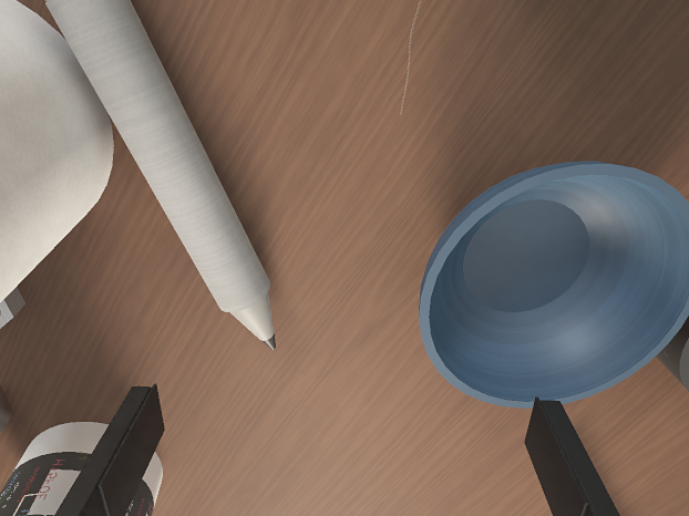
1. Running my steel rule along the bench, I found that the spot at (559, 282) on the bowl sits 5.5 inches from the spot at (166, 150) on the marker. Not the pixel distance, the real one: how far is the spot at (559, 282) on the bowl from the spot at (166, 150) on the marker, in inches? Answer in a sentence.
It comes to 5.5 inches.
